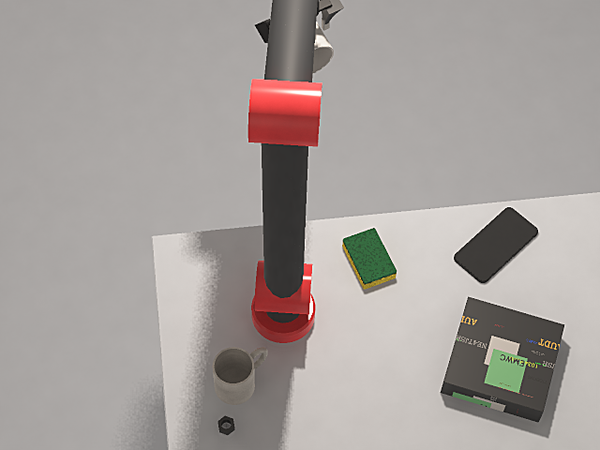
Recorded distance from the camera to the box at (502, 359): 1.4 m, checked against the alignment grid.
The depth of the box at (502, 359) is 1.4 m.
